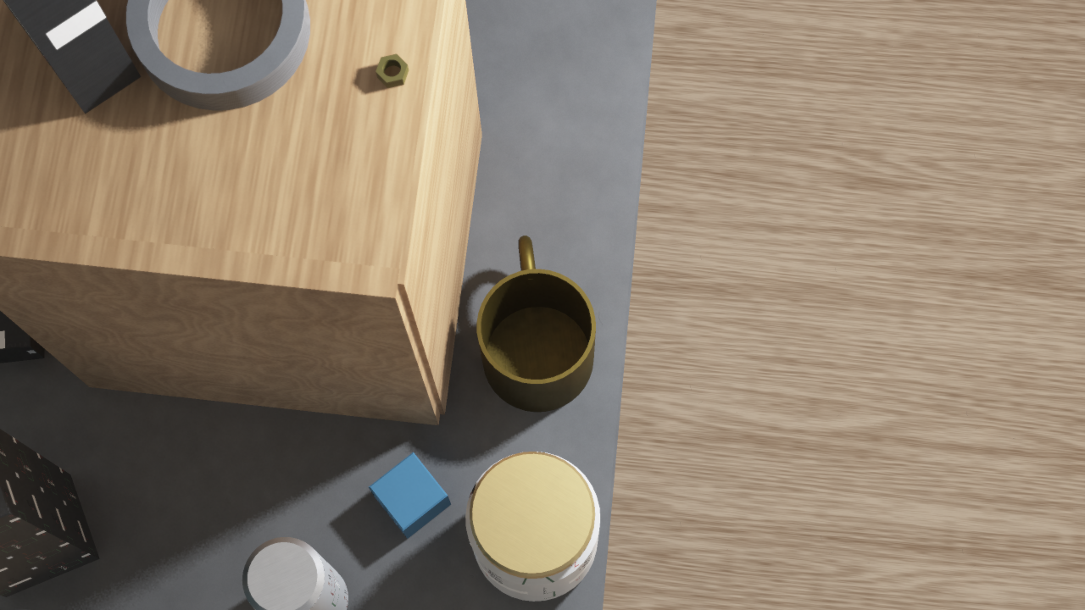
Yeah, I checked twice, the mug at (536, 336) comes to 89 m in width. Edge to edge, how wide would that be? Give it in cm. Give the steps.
89 m can't be right, so I'll go by the picture.
Distance from the camera ≈ 118.8 cm
Edge pixels: (483, 300), (592, 363)
Apparent size = √((592 − 483)² + (363 − 300)²) = 126 px
Focal length ≈ 1700 px
Real size = distance from the camera × apparent size / focal length = 118.8 × 126 / 1700 = 8.8 cm
